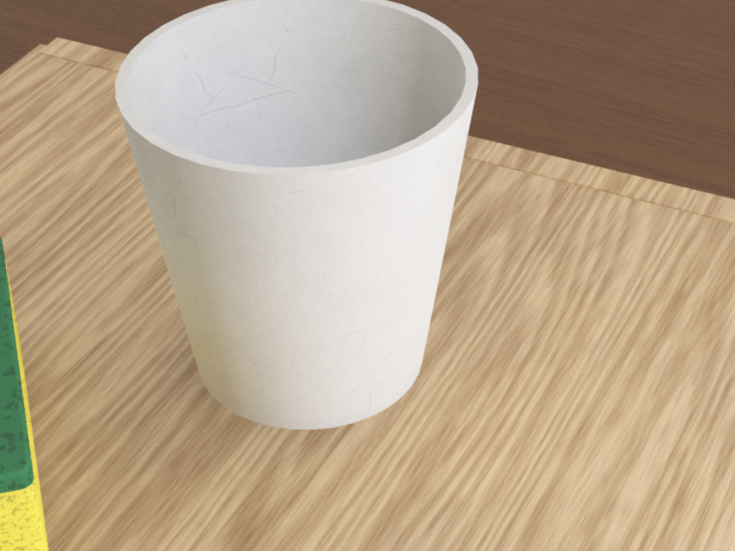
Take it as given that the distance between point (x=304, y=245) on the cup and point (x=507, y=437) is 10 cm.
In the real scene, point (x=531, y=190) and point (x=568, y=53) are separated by 164 cm, point to point.
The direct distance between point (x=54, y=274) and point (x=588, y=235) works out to 19 cm.
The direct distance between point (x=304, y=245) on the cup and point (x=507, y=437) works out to 10 cm.
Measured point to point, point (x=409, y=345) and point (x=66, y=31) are 188 cm apart.
